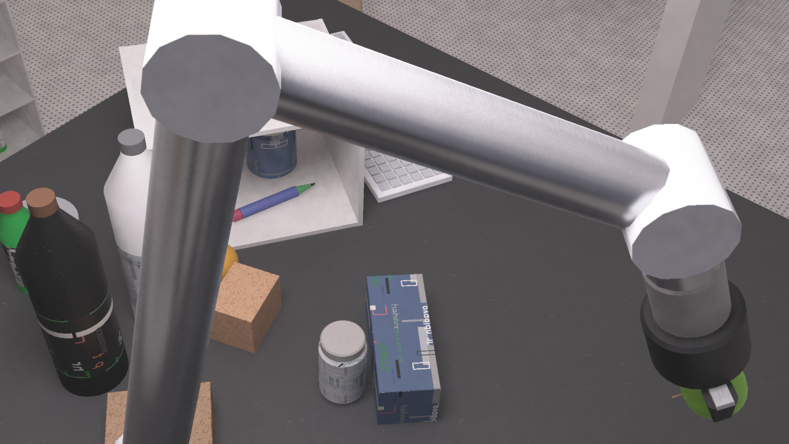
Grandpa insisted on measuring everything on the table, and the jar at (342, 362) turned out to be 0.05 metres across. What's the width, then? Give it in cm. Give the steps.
Actual size ≈ 5.0 cm (from the question)
No estimate is needed, so the answer is 5.0 cm.
